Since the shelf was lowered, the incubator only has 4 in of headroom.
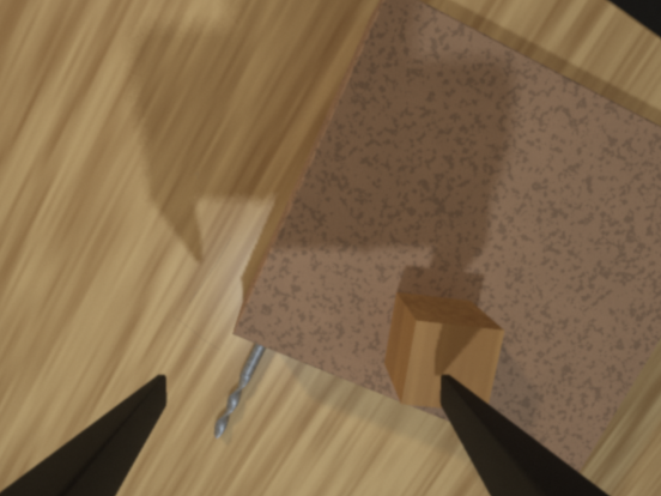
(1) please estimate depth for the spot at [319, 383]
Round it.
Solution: 9 in.
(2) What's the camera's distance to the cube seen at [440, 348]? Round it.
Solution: 6 in.
